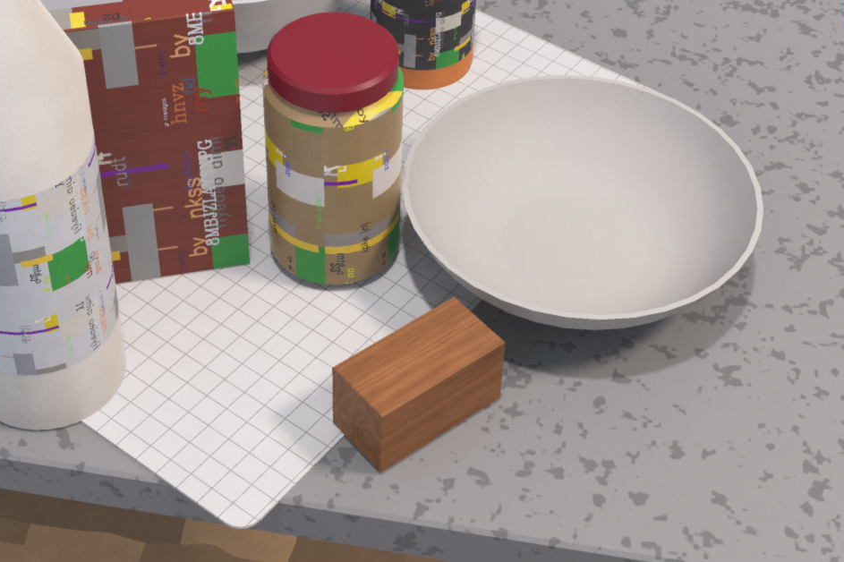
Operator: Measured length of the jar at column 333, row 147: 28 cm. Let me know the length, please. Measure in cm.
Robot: 28 cm
